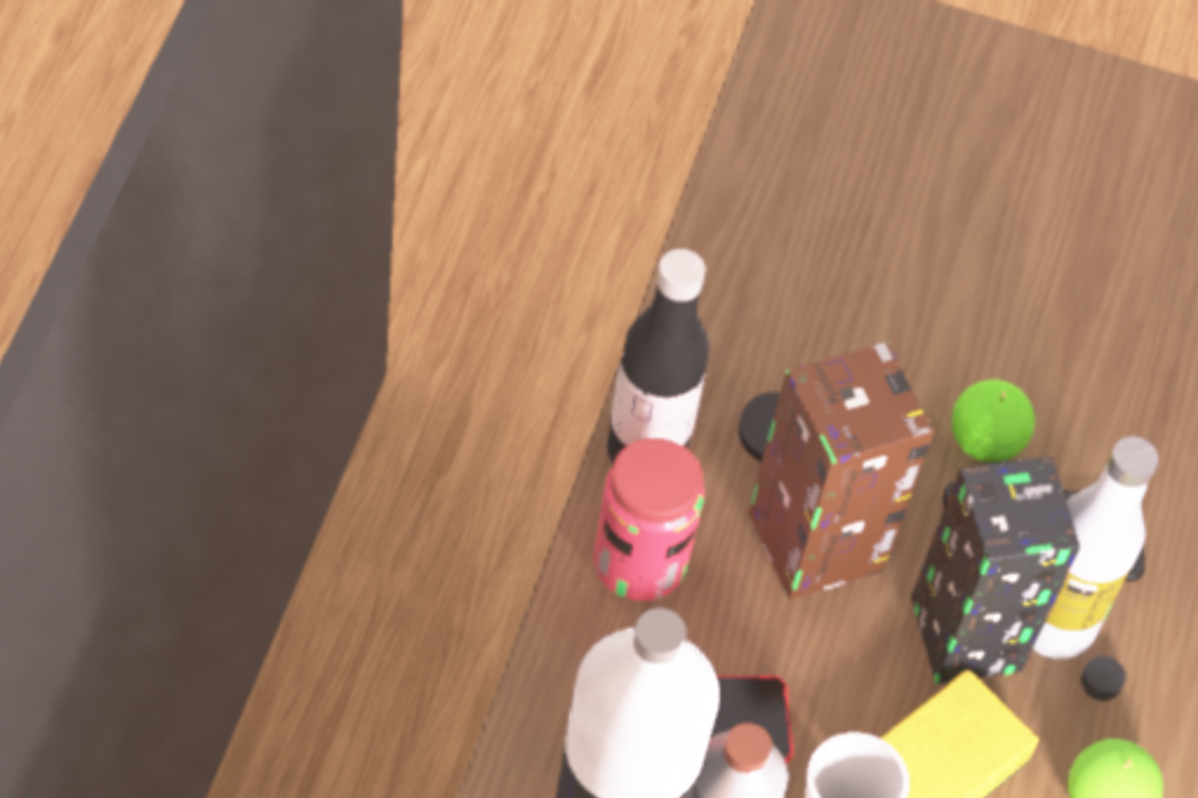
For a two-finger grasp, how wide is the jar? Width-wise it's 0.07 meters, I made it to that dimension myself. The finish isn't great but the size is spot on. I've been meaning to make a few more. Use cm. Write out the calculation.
Real size = 7.0 cm, as given
So the width is 7.0 cm.
